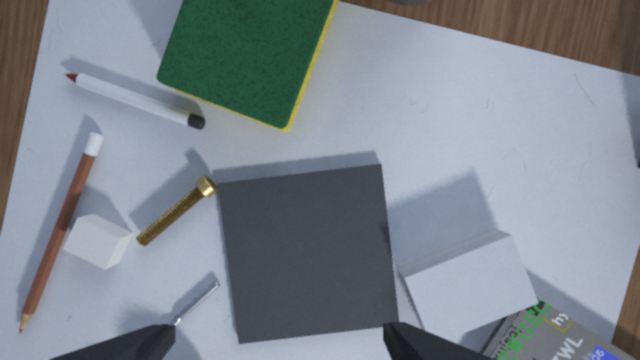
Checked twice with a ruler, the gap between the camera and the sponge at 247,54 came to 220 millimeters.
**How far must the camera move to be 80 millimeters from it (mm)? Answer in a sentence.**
It works out to 140 millimeters.

